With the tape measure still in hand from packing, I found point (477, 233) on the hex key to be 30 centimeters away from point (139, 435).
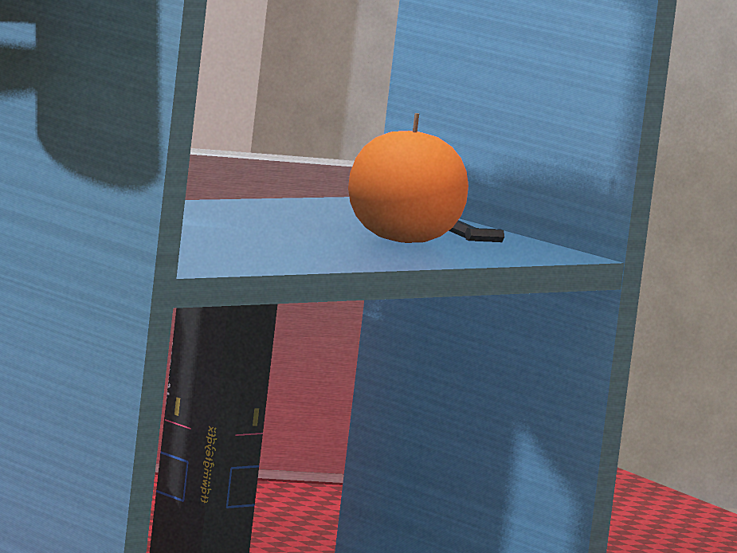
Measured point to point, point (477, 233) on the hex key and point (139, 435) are 30 centimeters apart.
